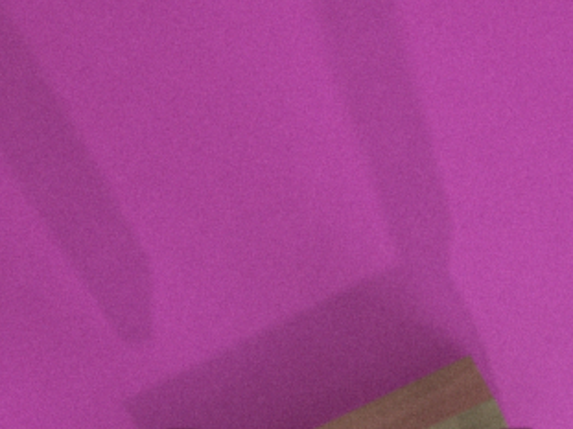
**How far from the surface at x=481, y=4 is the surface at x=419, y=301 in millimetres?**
roughly 66 millimeters

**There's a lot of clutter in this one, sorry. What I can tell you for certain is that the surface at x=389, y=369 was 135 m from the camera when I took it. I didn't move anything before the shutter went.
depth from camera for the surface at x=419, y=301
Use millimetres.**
roughly 130 millimeters

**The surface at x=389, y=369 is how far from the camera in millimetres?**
I think there's been a mix-up: it looks like 135 millimeters, not 135 m.

